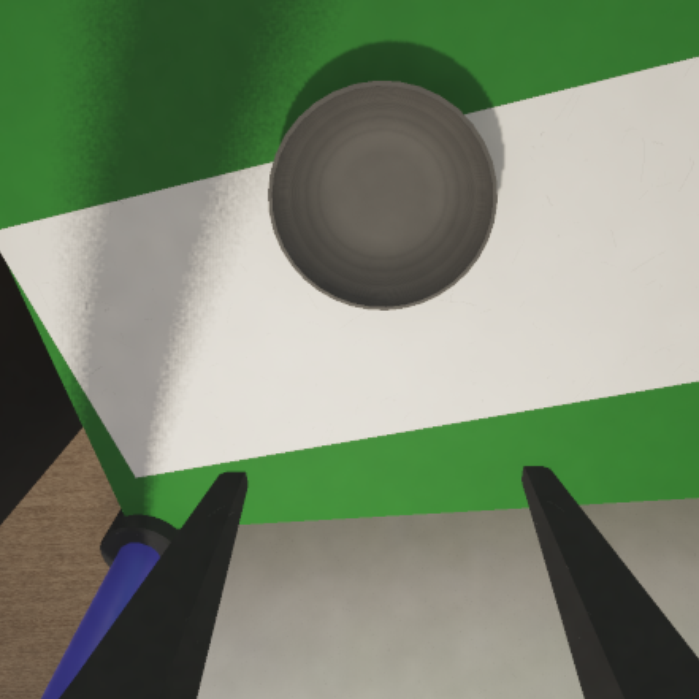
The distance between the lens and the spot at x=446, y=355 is 45 cm.
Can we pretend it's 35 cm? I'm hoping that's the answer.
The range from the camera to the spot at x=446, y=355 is 45 cm.
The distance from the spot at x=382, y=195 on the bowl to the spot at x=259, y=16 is 15 cm.
